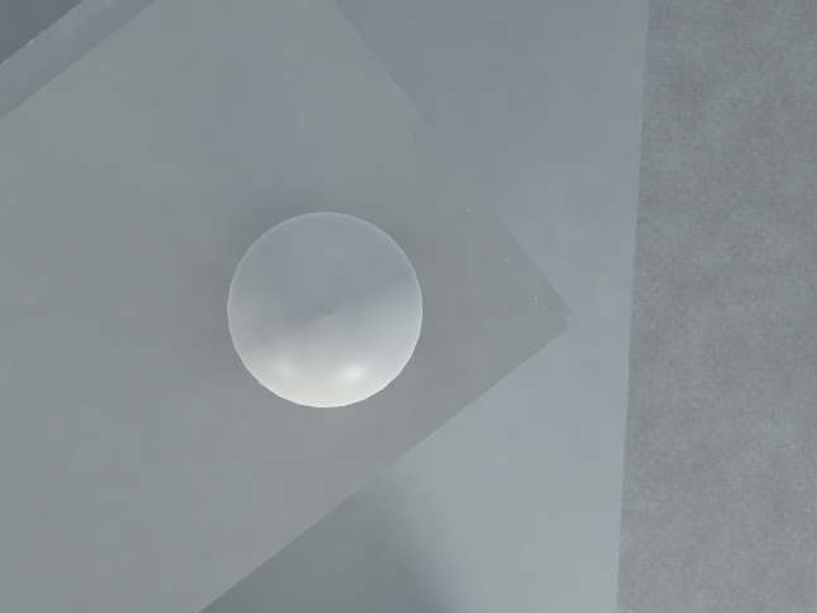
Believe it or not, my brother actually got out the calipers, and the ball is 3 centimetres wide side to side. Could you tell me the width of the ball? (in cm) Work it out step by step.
Physical size ≈ 3.0 cm (from the question)
There's nothing to calculate: the width is 3.0 cm.
